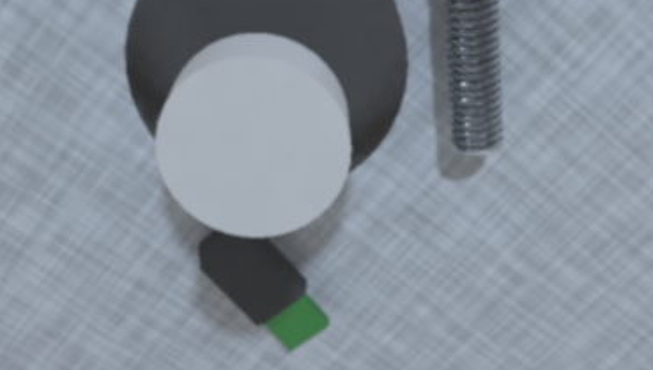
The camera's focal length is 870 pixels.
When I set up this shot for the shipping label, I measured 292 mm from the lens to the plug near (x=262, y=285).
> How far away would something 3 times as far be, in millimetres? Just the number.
876
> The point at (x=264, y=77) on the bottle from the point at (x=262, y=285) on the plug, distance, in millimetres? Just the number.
171
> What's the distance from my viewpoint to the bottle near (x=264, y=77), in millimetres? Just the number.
129
